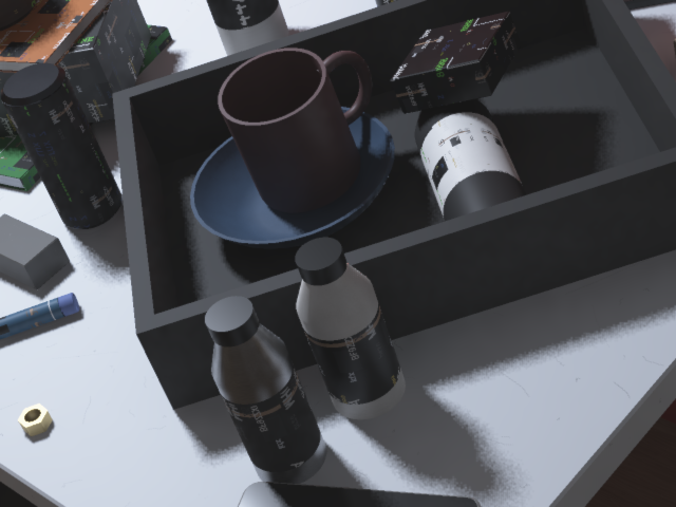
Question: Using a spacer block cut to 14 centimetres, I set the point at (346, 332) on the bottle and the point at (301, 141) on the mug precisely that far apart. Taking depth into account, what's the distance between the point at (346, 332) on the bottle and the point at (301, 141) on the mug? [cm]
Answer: 14

